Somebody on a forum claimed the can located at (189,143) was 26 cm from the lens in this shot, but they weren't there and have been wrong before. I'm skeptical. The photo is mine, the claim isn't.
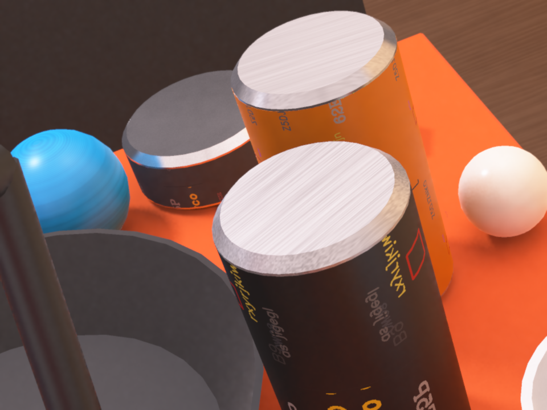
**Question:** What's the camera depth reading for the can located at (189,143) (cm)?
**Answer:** 59.6 cm

